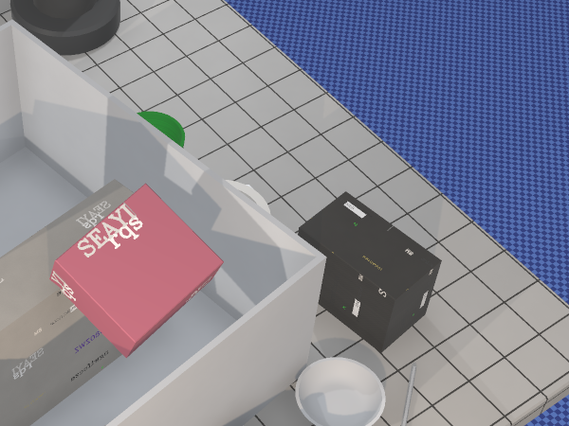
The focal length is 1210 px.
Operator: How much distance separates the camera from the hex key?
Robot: approx. 109 centimeters
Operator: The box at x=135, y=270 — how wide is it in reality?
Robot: approx. 11 centimeters
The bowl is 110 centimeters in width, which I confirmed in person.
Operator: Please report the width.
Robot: About 8 centimeters, going by the photo. Is 110 centimeters a typo?
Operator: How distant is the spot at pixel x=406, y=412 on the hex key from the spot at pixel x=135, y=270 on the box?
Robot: approx. 30 centimeters
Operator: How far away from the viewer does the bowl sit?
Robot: approx. 110 centimeters
